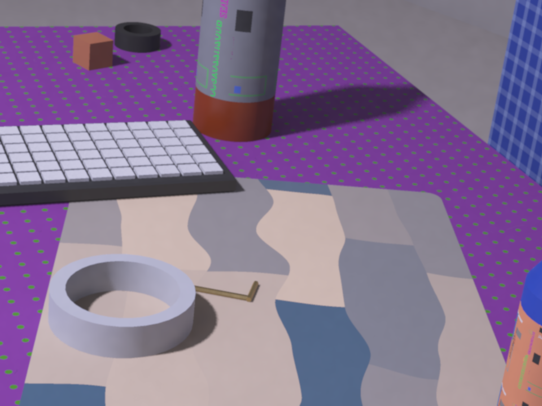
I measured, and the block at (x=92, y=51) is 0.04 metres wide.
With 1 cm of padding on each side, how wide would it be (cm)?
That comes to 6 cm.

